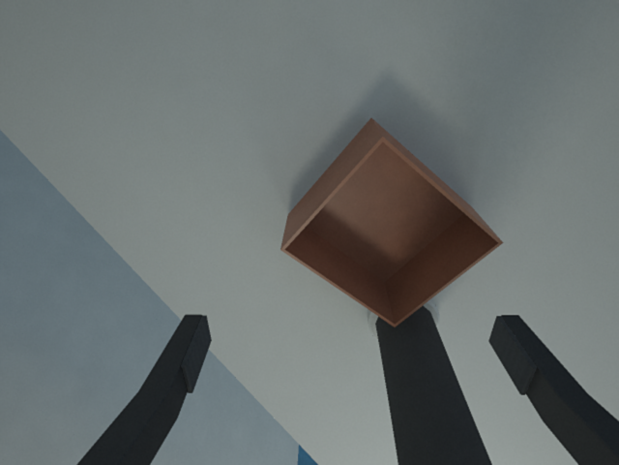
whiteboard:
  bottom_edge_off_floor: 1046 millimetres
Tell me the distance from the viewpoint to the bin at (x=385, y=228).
Around 390 millimetres.

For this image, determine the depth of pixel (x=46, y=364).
Looks like 490 millimetres.

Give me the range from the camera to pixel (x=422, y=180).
361 millimetres or so.

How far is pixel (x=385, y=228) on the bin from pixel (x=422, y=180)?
roughly 66 millimetres

